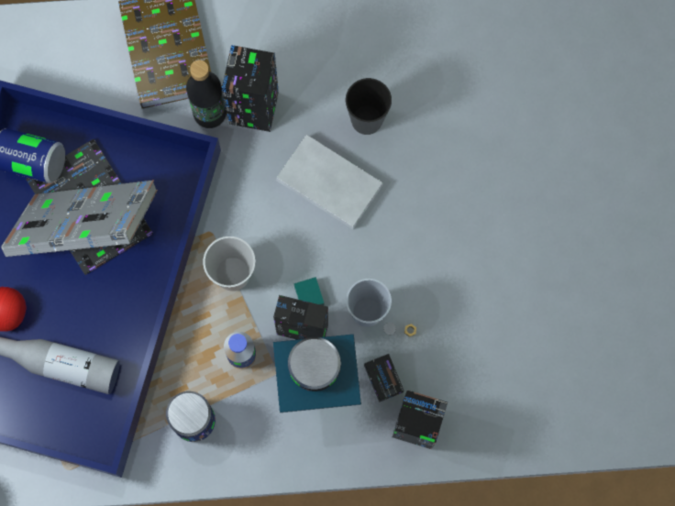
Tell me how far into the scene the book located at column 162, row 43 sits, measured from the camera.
about 2.7 m
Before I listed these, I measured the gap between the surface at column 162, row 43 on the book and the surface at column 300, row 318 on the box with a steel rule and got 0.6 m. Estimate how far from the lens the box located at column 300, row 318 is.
about 2.45 m
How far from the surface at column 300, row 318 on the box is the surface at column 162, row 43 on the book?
0.6 m
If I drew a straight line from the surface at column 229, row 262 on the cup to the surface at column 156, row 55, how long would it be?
about 0.4 m
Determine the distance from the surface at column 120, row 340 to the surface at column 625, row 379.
about 0.88 m
